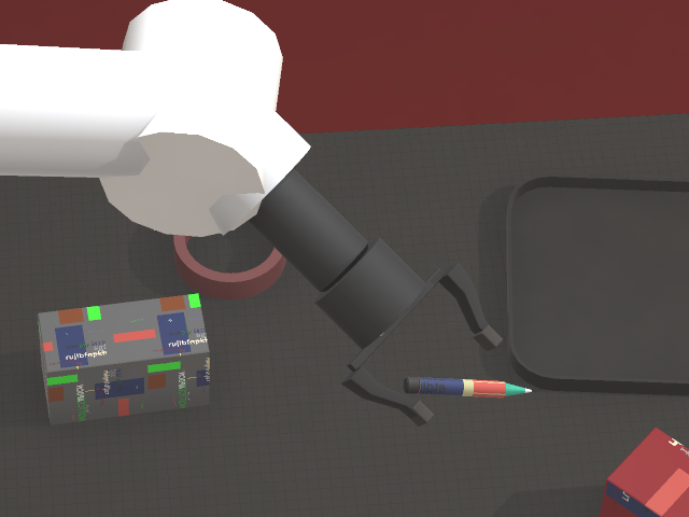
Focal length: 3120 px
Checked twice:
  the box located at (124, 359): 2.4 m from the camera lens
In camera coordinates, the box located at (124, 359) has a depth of 2.4 m.
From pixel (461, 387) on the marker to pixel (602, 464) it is 0.4 m.
